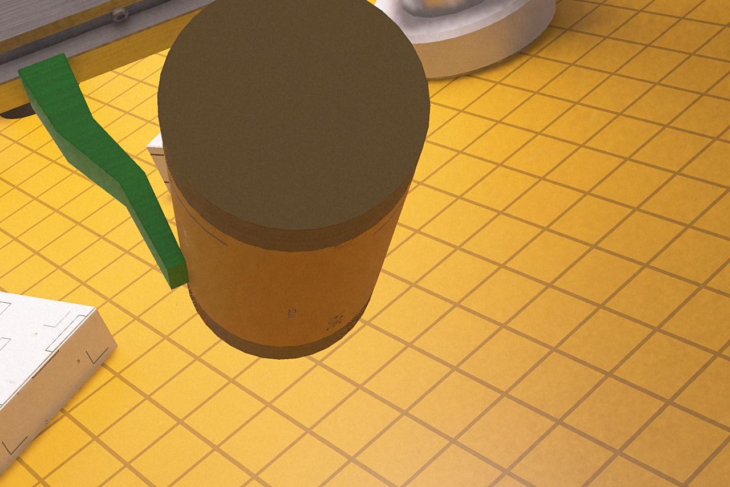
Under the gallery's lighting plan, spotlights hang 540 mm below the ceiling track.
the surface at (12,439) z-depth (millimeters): 669
